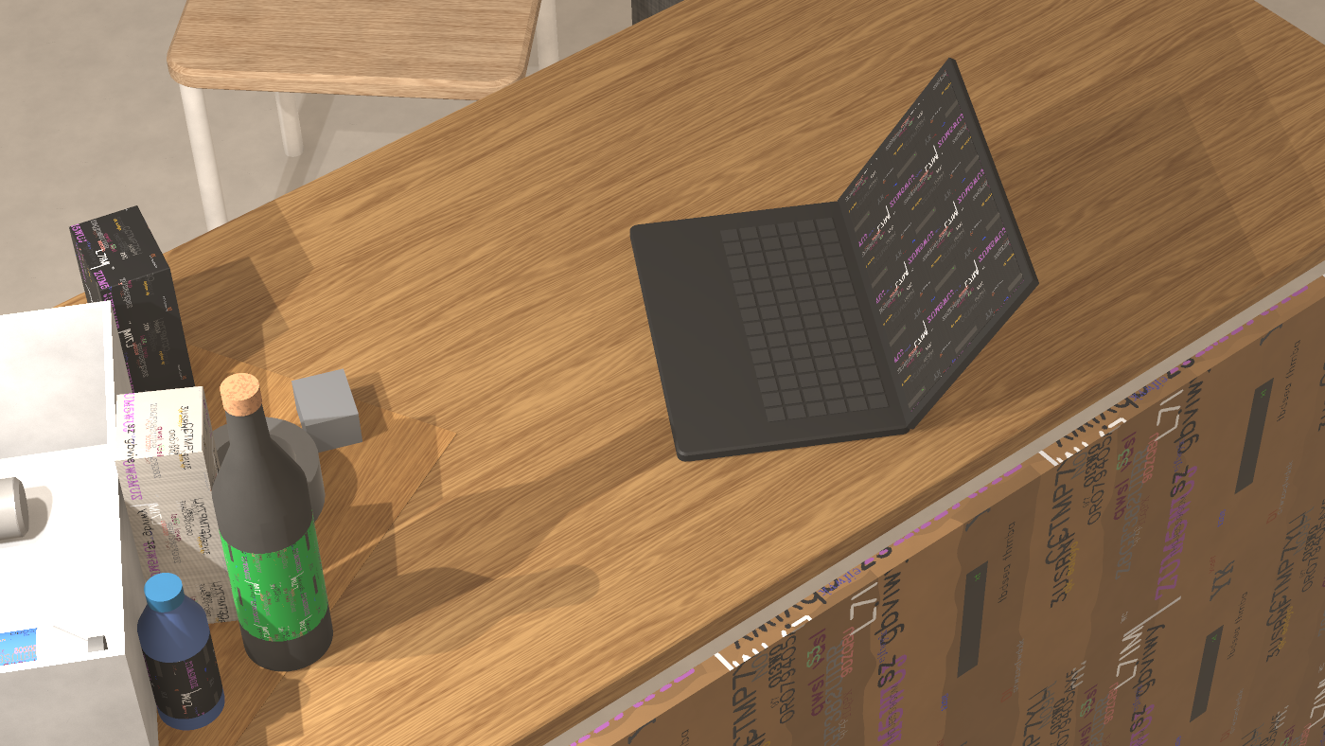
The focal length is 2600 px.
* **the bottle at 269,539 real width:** 0.07 meters
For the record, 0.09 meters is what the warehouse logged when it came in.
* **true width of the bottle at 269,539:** 0.09 meters
